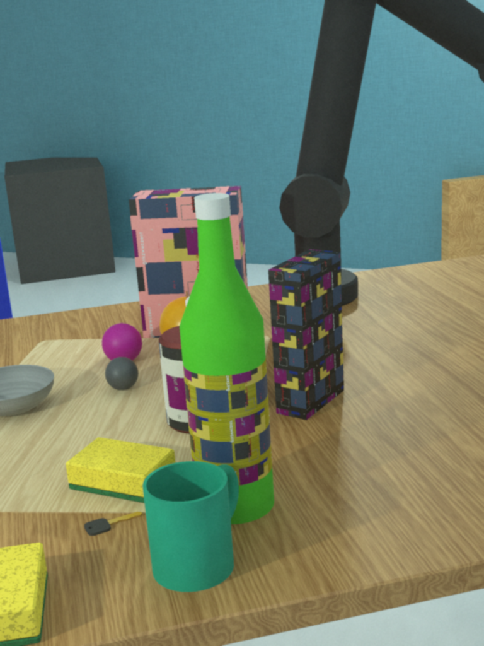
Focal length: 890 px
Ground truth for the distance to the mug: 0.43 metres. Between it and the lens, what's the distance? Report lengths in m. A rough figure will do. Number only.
0.43

